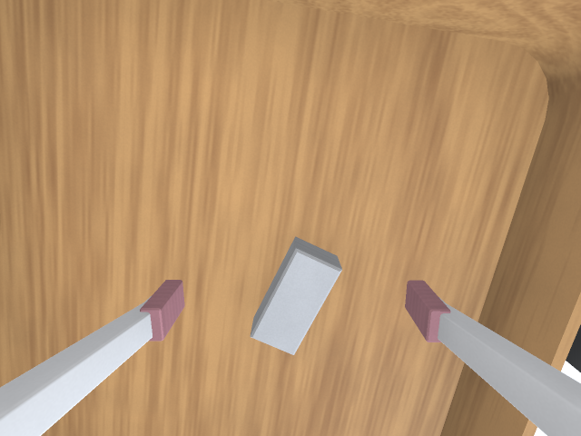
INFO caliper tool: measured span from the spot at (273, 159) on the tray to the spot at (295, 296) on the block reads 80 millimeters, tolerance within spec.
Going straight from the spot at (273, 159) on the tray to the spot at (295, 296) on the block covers 80 millimeters.
